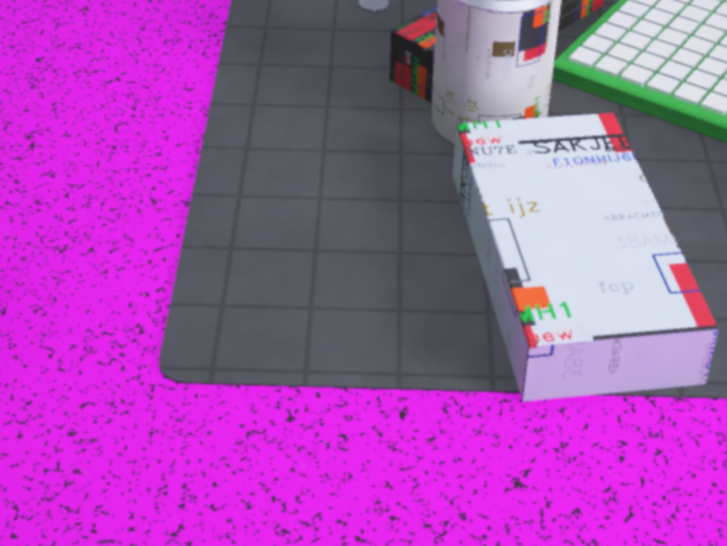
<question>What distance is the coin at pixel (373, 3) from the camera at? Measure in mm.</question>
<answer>999</answer>
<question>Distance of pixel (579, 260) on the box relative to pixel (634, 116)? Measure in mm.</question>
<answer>206</answer>
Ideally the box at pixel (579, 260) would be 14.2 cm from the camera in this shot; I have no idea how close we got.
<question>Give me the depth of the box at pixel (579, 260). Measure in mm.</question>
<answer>728</answer>
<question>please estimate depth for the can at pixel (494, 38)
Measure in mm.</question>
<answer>804</answer>
